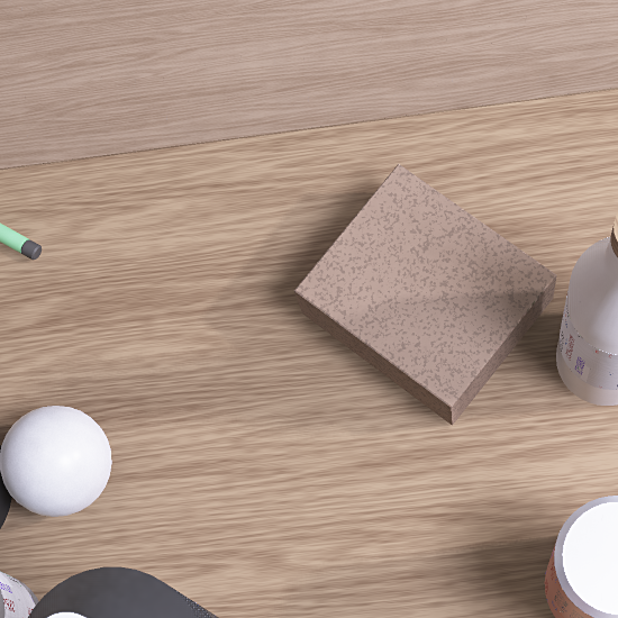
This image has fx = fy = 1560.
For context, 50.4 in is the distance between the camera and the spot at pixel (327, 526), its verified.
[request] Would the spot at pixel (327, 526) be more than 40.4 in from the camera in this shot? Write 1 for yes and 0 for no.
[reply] 1
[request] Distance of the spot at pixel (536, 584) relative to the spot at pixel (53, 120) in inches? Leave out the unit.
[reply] 70.1
